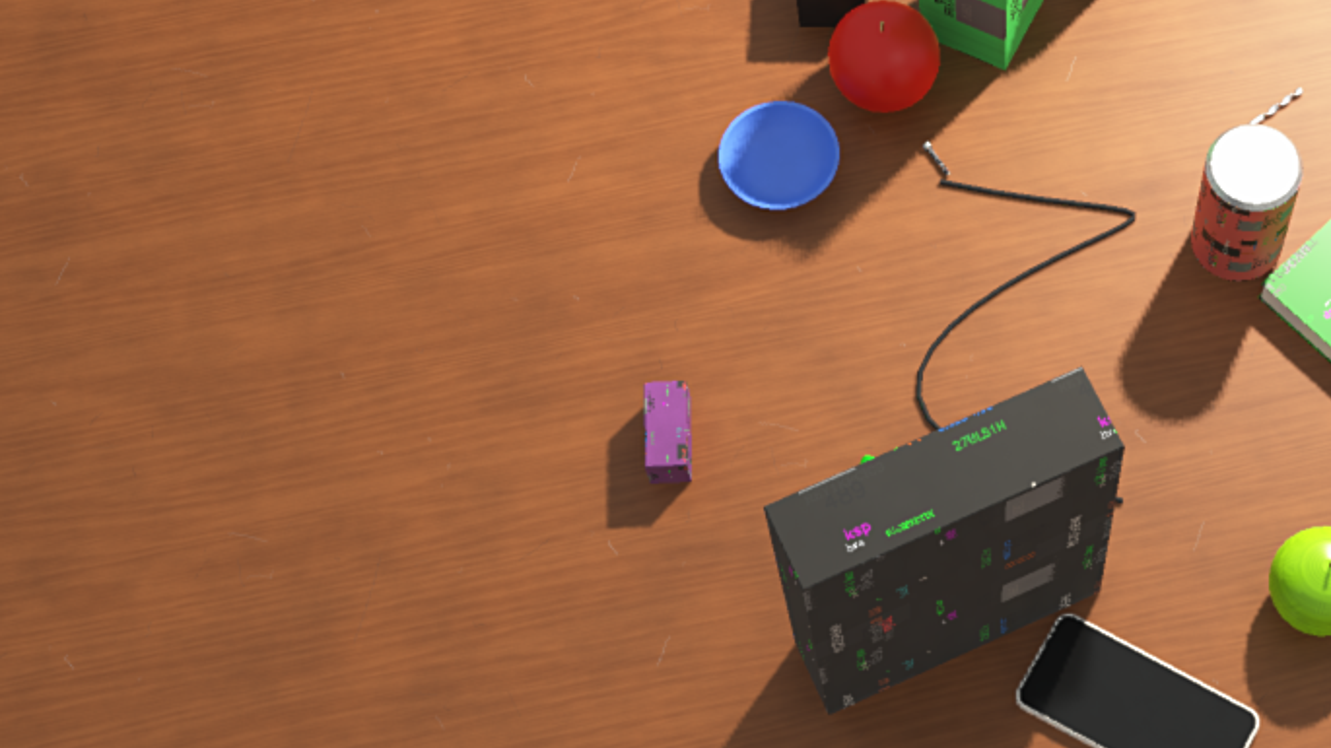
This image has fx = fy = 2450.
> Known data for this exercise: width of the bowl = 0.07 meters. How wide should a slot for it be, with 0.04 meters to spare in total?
0.11 meters
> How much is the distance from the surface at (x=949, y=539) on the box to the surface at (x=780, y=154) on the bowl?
0.39 meters
